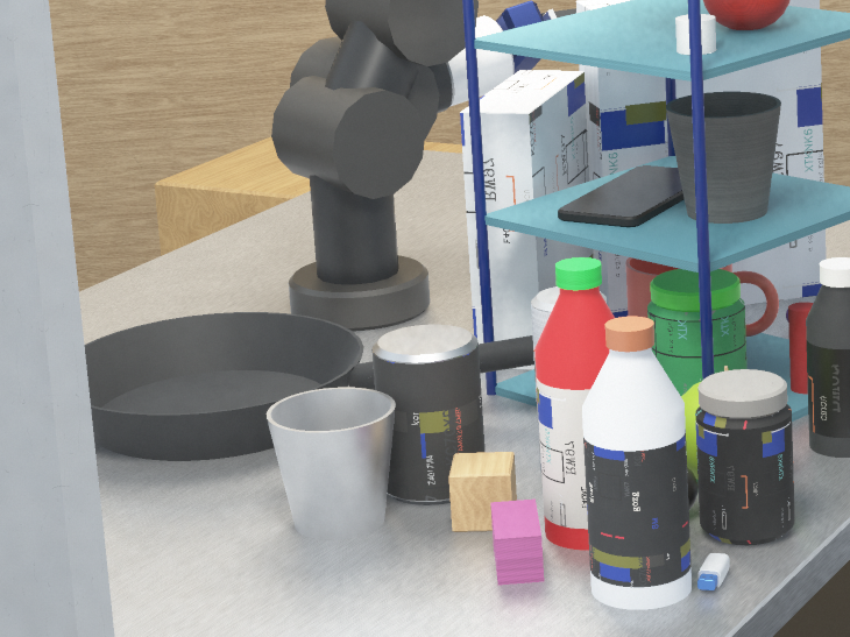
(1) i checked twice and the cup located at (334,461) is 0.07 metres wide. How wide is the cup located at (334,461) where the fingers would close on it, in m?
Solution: 0.07 metres
